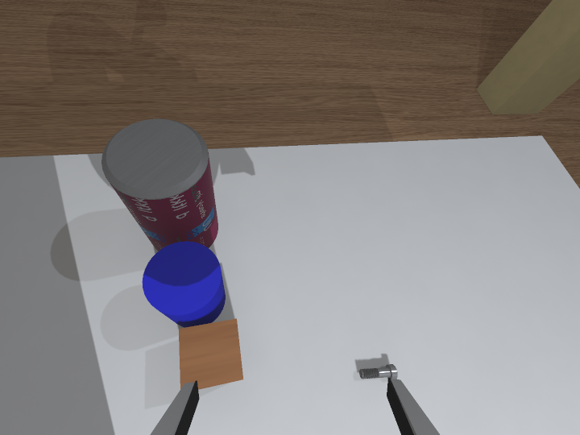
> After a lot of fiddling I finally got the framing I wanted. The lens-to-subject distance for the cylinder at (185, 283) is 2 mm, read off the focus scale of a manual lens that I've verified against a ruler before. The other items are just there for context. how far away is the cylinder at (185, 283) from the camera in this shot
It looks closer to 199 mm, so I'd double-check that 2 mm.
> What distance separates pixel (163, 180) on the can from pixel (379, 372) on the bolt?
235 mm
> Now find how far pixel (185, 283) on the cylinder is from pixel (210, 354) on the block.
53 mm
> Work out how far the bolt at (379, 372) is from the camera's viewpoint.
256 mm
